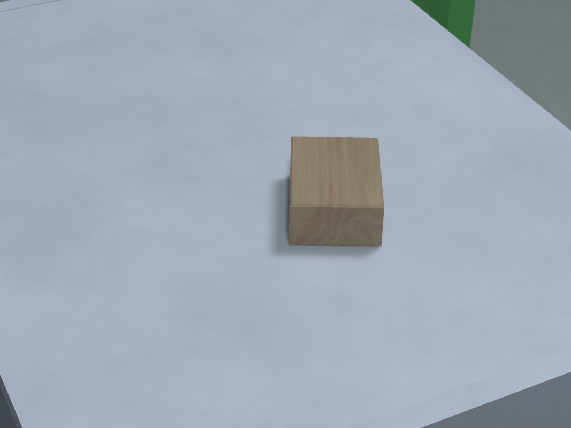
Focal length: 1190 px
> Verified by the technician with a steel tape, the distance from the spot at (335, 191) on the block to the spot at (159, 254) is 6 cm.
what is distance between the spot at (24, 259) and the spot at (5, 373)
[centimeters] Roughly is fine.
5 cm
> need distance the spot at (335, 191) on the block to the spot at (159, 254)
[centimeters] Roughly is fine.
6 cm
